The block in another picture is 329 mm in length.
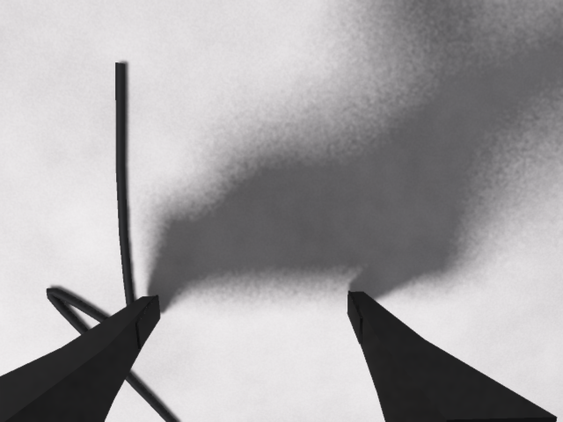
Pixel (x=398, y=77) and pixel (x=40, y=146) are 124 mm apart.
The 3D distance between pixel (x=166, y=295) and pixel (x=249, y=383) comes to 51 mm.
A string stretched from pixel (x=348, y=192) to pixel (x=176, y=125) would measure 65 mm.
